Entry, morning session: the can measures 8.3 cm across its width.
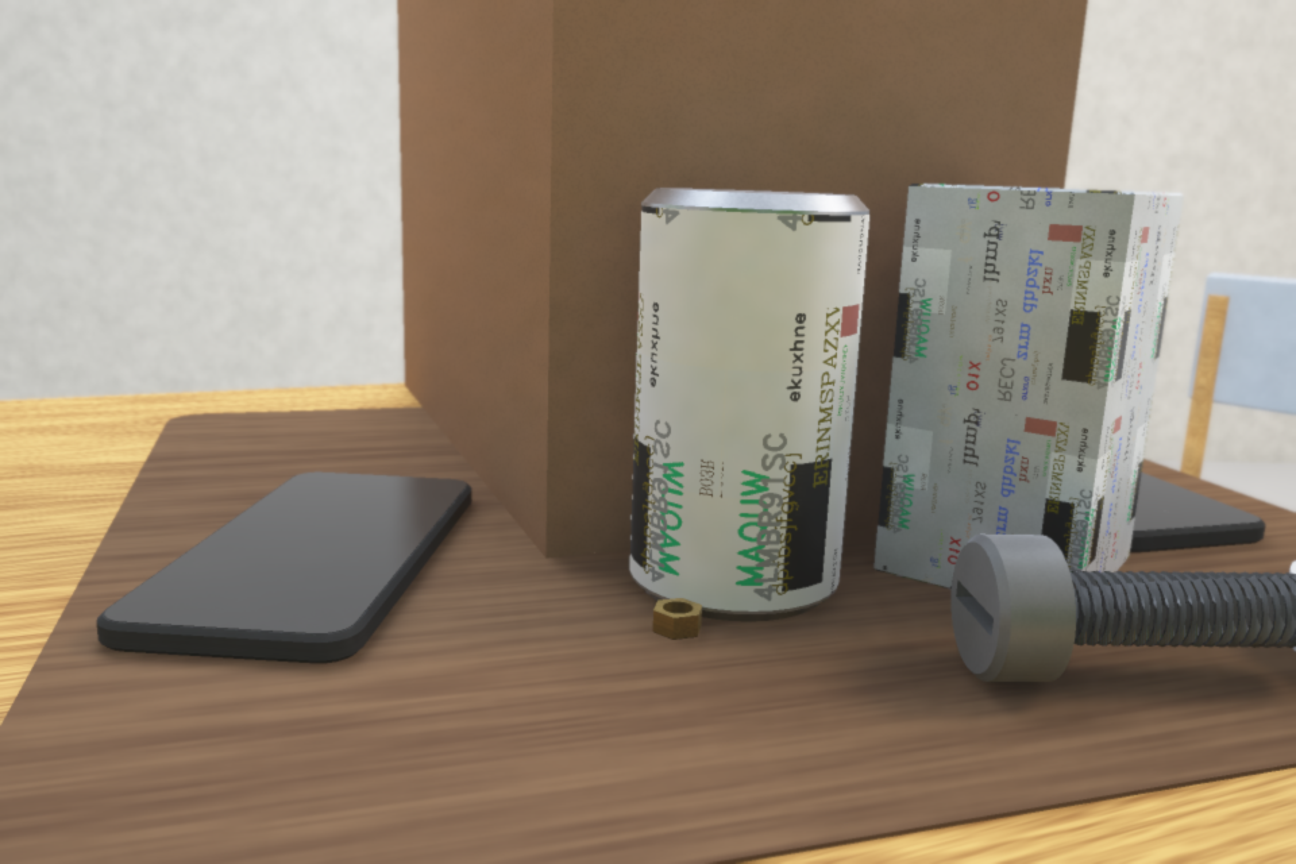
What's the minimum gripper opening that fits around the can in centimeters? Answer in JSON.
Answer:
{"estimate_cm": 8.3}
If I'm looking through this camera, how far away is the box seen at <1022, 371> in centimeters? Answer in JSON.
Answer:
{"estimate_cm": 41.5}
